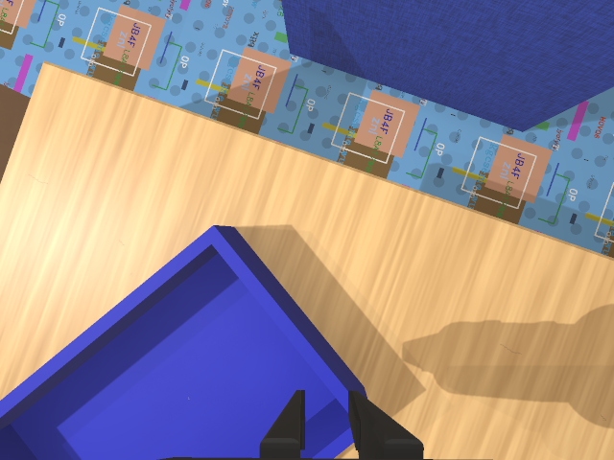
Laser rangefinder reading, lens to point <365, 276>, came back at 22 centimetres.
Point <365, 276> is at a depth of 22 centimetres.
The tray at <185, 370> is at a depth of 22 centimetres.
